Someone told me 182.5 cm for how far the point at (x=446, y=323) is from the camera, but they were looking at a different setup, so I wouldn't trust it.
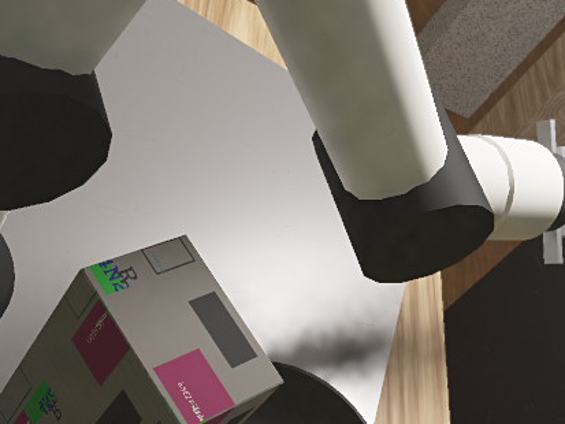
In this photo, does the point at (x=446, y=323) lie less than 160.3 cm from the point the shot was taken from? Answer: yes
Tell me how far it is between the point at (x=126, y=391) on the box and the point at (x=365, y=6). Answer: 21.5 cm
